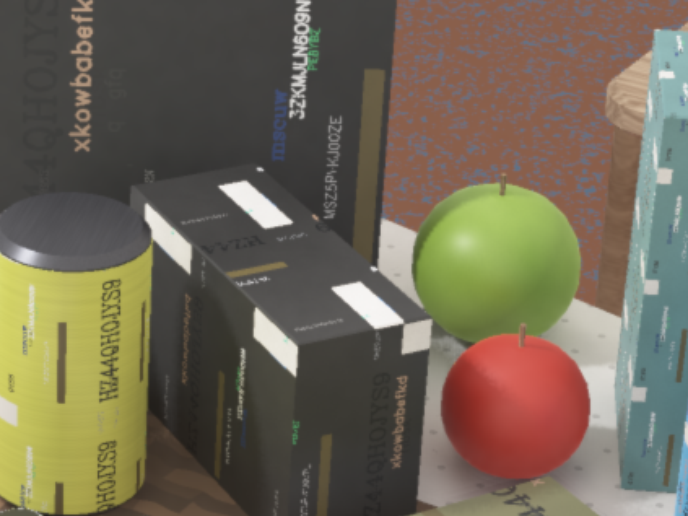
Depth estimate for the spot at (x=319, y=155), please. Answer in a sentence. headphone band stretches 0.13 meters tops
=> I'd estimate 1.38 meters.
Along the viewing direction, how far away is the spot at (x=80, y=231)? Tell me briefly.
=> About 1.24 meters from the camera.
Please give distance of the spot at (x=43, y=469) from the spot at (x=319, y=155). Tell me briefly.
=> Roughly 0.21 meters.
